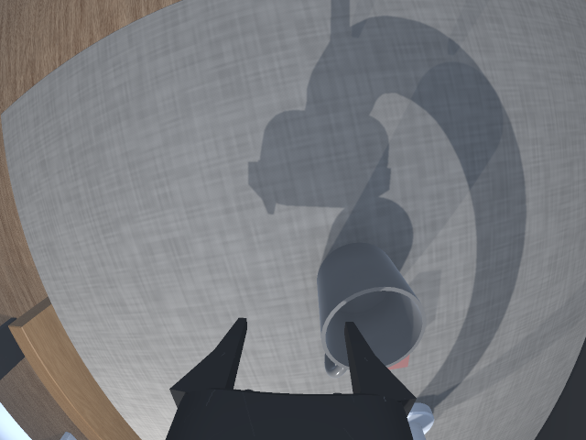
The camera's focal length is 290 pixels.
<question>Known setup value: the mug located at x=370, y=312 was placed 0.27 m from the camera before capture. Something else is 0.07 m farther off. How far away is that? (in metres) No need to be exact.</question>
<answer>0.34 m.</answer>
